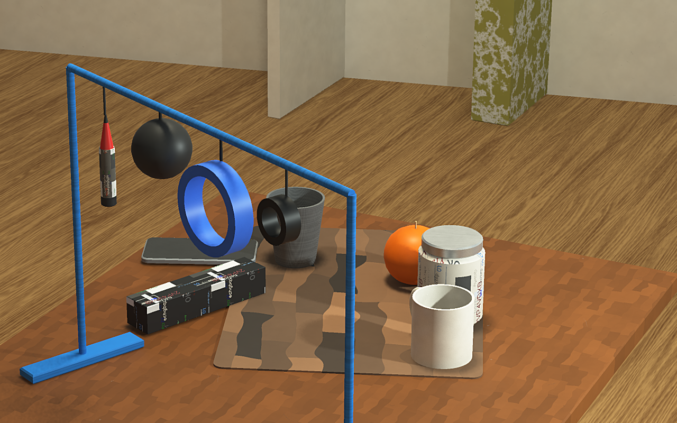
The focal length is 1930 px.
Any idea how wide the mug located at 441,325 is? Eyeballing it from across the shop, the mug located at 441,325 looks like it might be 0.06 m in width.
Approx. 0.07 m.
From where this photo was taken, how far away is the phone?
Approx. 2.64 m.
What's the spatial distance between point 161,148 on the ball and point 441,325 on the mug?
Approx. 0.45 m.
